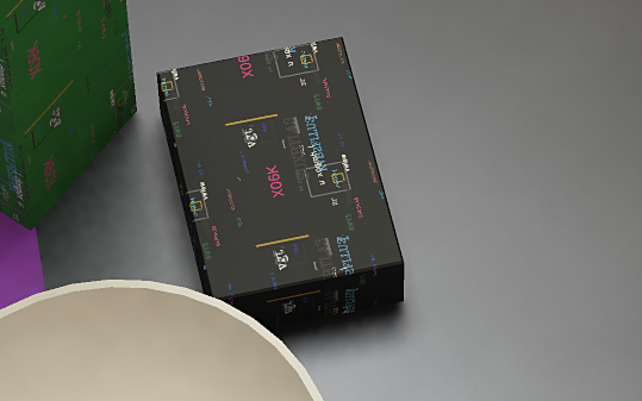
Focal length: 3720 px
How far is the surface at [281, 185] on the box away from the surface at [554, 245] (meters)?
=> 0.1
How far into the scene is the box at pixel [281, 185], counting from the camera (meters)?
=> 1.33
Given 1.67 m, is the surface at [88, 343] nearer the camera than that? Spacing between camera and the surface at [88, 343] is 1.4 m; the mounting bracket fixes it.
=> yep
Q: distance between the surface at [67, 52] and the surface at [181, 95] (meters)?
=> 0.07
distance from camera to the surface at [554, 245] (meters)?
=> 1.45
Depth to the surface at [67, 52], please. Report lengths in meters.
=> 1.39
